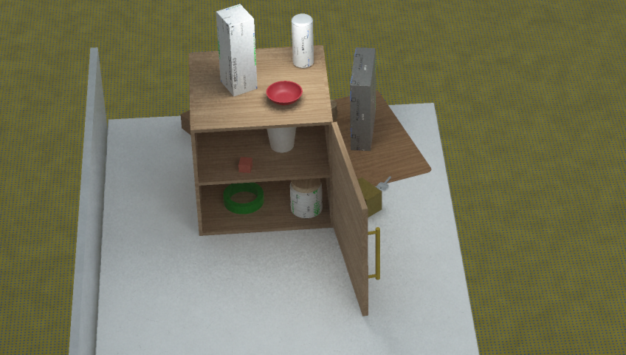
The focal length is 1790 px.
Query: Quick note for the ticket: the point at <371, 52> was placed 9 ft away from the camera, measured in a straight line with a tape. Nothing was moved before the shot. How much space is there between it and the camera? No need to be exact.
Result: 9 ft.
